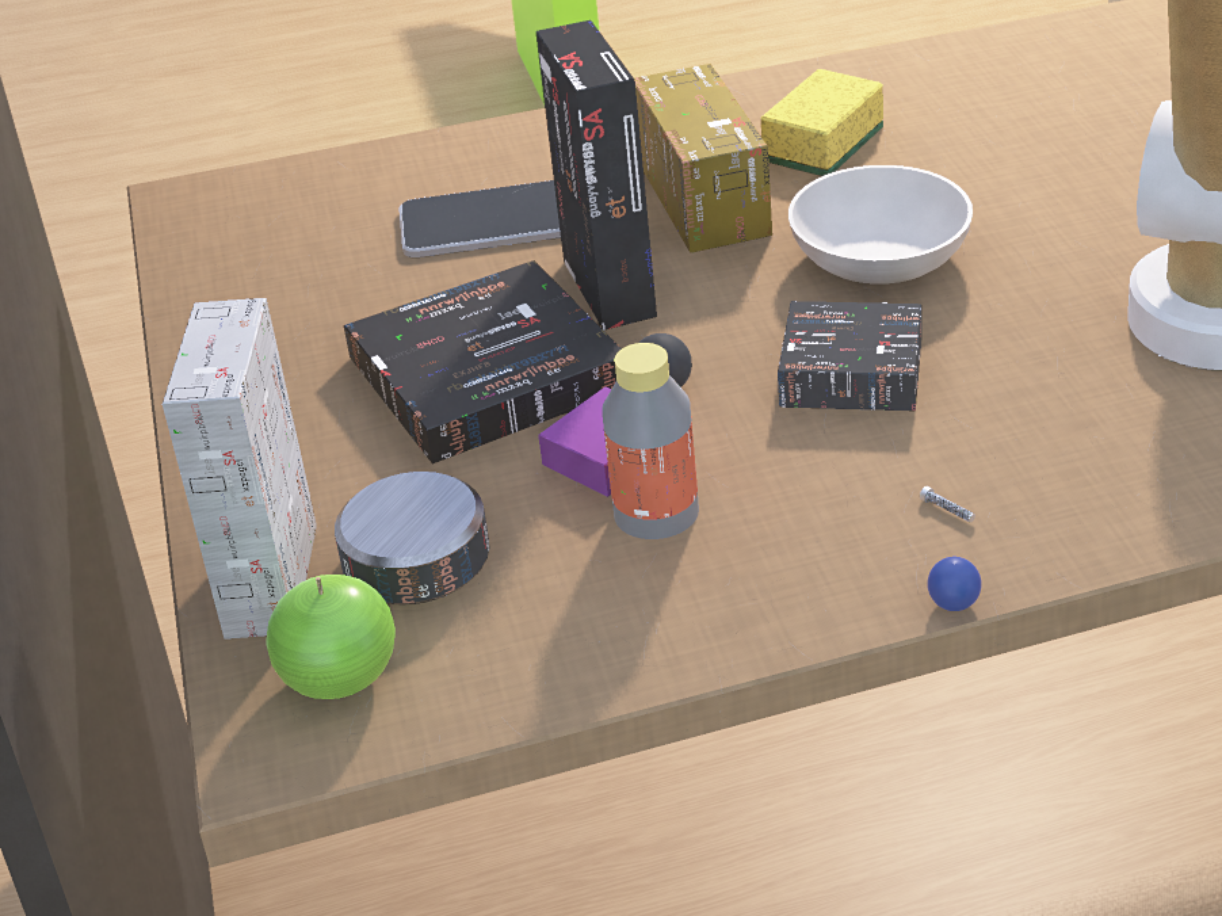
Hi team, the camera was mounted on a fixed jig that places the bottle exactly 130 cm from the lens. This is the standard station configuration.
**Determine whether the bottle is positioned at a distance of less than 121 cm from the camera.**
no

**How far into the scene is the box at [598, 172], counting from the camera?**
approx. 148 cm

